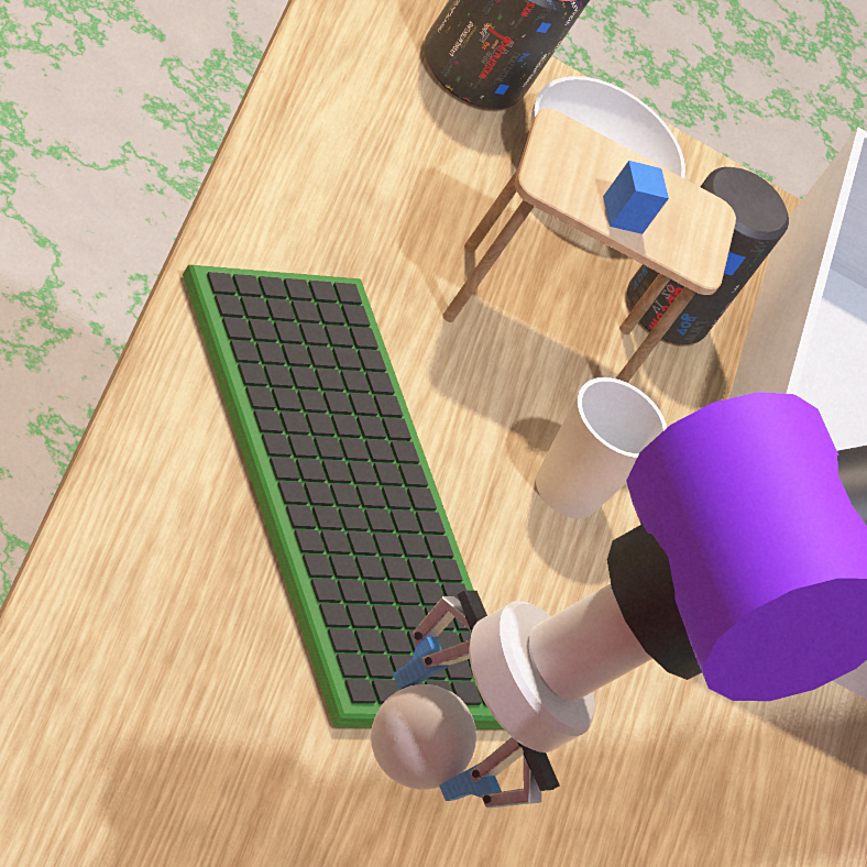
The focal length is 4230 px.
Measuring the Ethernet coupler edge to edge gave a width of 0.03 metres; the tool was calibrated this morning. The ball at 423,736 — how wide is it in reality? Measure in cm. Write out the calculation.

Distance ≈ 226.2 cm
Endpoints: (380, 764), (467, 706)
Apparent size = sqrt((467 - 380)^2 + (764 - 706)^2) = 105 px
True size = distance * apparent size / focal length = 226.2 * 105 / 4230 = 5.6 cm
